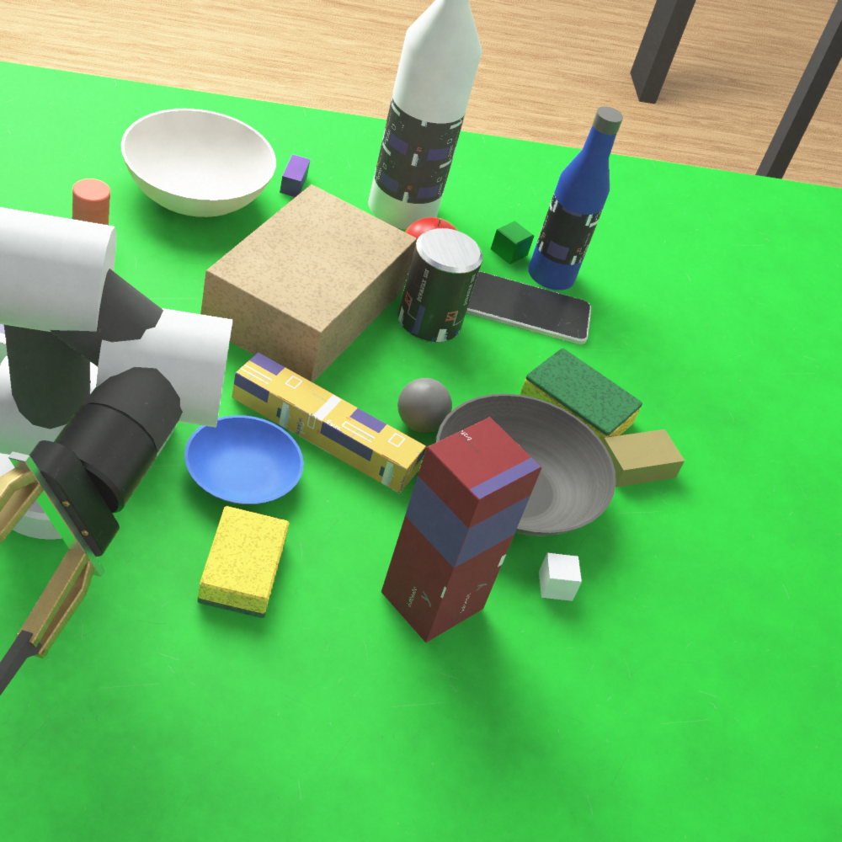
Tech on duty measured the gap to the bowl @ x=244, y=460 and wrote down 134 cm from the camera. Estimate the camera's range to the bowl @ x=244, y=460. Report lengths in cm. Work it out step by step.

Distance from the camera = 134.0 cm, as given
Answer: 134.0 cm
